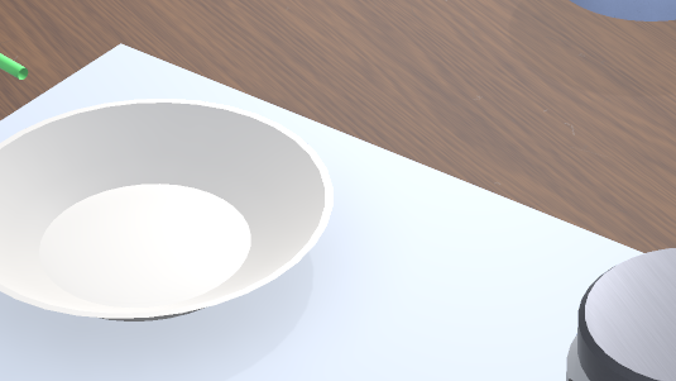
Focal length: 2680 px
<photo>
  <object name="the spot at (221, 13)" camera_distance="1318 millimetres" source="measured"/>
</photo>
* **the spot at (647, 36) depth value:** 1287 millimetres
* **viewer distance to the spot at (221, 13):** 1318 millimetres
